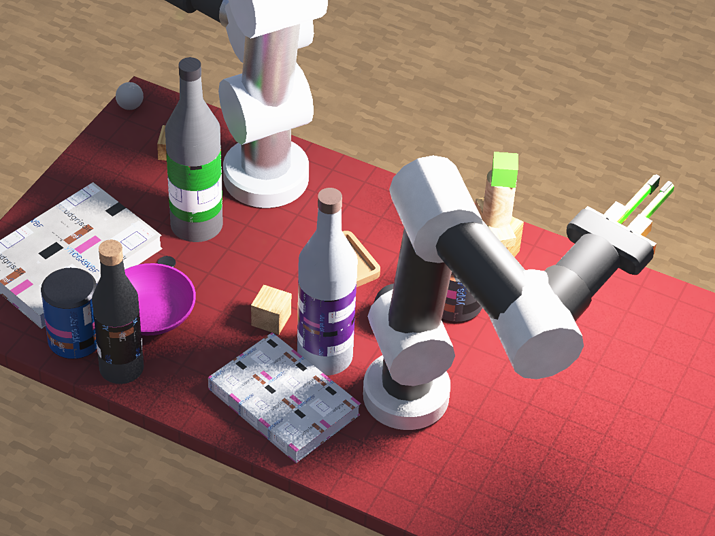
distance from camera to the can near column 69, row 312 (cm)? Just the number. 236
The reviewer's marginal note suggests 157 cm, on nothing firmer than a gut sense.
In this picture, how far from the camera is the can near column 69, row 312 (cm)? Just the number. 236
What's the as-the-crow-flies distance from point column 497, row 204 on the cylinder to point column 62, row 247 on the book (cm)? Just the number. 61
